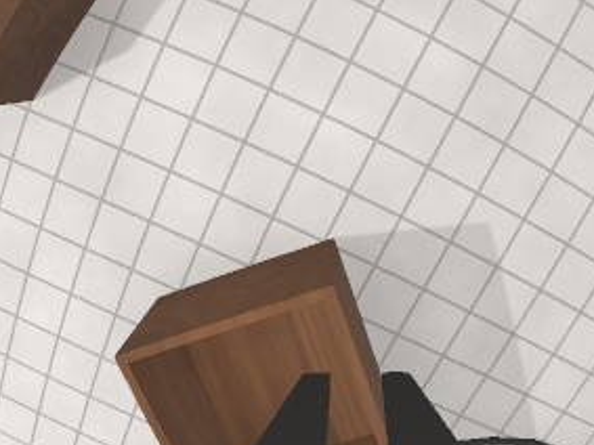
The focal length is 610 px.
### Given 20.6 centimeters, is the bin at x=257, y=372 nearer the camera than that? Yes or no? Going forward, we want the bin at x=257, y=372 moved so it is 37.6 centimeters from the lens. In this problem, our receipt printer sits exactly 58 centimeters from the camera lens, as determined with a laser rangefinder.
no

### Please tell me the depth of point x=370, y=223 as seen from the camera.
roughly 25.5 centimeters

